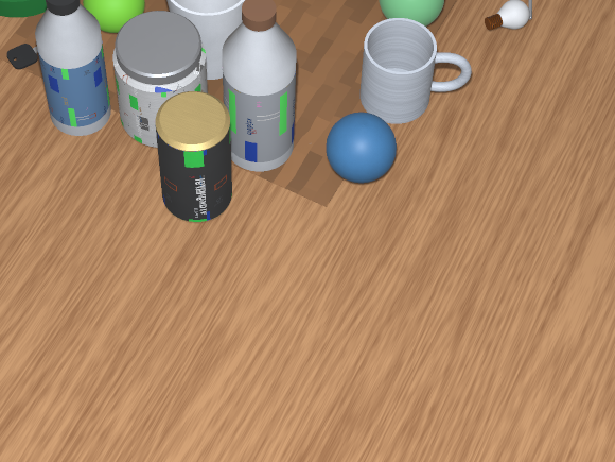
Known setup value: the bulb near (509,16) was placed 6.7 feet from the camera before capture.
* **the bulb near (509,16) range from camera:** 6.7 feet
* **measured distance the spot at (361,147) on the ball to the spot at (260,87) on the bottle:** 0.5 feet
